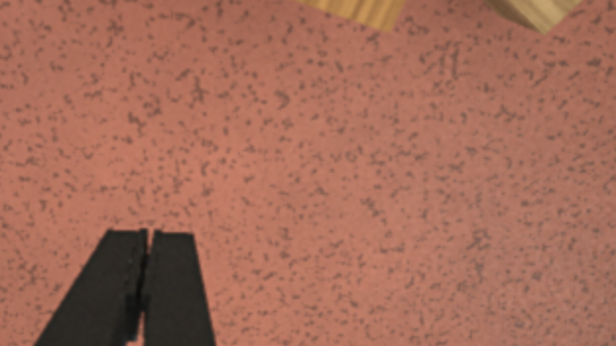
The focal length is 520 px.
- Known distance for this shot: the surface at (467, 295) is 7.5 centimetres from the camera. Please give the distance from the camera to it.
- 7.5 centimetres
